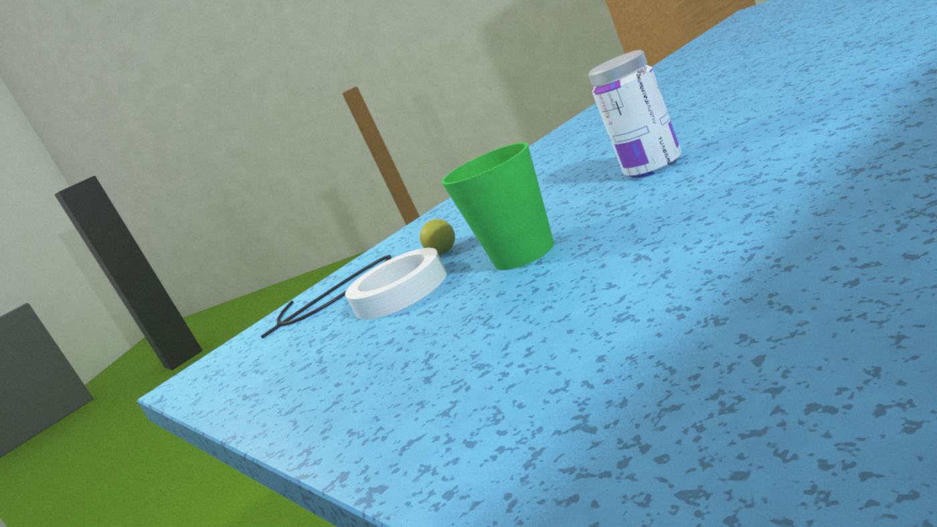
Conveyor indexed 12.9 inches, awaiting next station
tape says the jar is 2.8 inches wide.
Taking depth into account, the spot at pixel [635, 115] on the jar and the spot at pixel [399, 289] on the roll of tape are 13.1 inches apart.
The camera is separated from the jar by 32.9 inches.
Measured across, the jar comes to 2.8 inches.
